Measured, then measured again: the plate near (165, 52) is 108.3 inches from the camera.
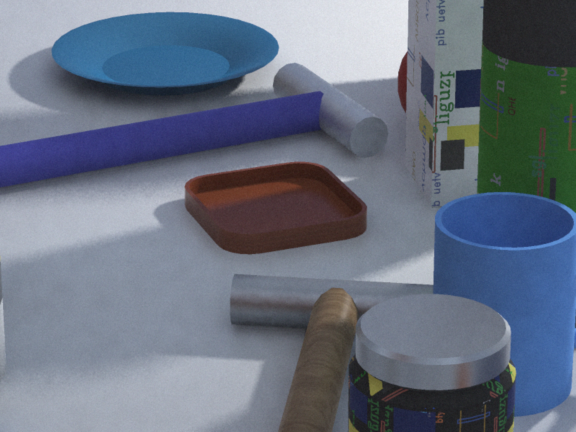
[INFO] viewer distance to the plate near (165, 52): 108.3 inches.
